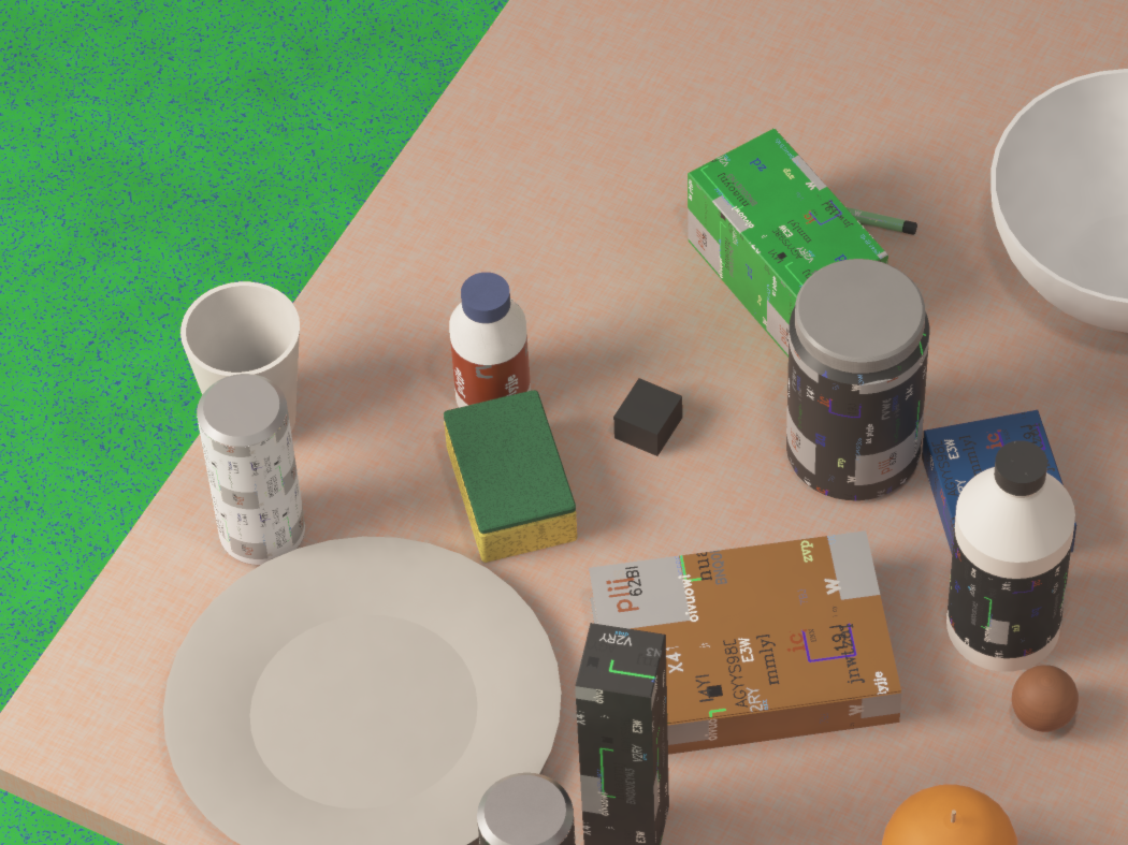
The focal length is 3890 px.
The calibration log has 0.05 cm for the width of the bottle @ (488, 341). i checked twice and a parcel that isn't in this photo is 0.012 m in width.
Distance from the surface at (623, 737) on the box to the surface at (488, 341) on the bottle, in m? About 0.34 m.
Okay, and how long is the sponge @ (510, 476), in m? About 0.1 m.
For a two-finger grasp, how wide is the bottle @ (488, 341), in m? That 0.05 cm doesn't fit this picture. I'd estimate 0.05 m.
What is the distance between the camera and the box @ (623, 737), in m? About 2.15 m.
